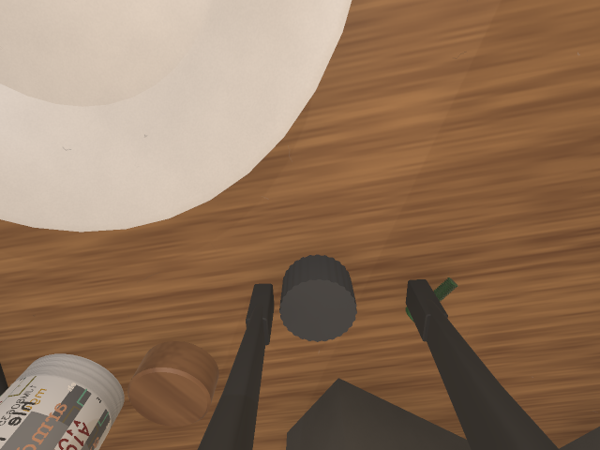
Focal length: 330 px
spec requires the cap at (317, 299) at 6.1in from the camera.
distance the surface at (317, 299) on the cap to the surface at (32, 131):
5.2in
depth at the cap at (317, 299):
5.6in
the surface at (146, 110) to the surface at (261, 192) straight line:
2.1in
